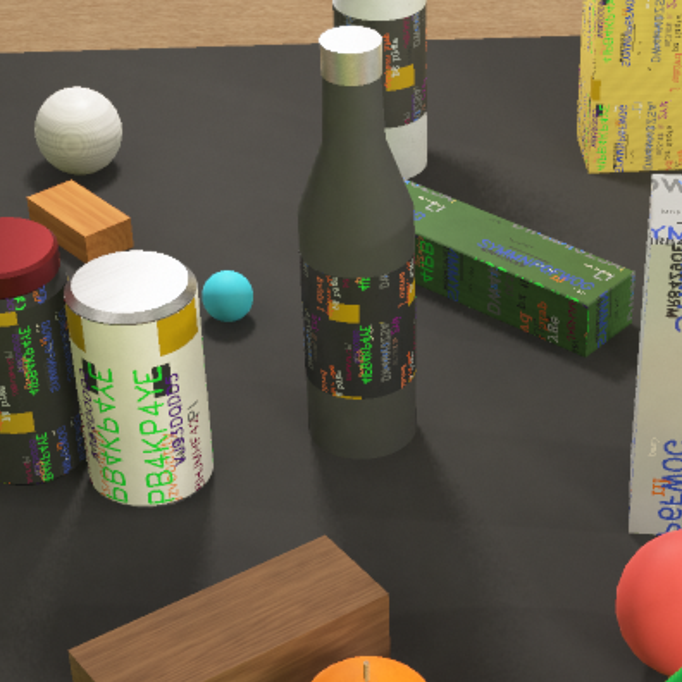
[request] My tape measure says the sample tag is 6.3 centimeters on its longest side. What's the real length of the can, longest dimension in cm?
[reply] Probably 13.3 centimeters.
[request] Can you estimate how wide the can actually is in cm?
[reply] Around 6.5 centimeters, I'd say.
